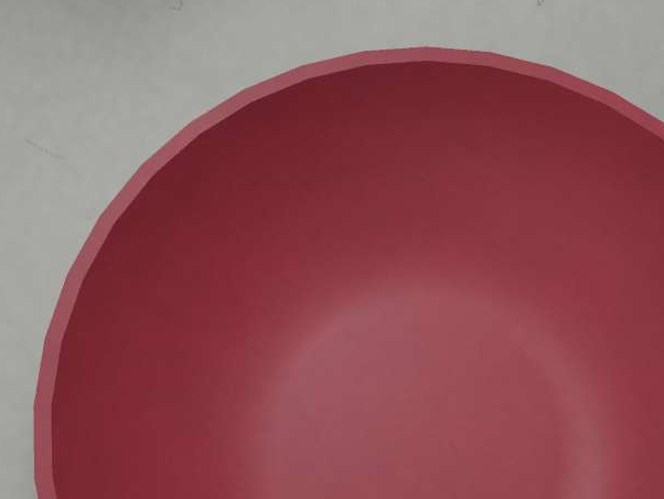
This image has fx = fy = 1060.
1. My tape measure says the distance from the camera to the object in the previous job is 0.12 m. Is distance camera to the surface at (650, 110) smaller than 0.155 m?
Nope.
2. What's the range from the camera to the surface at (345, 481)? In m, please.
0.209
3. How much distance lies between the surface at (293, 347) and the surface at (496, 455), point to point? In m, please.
0.046
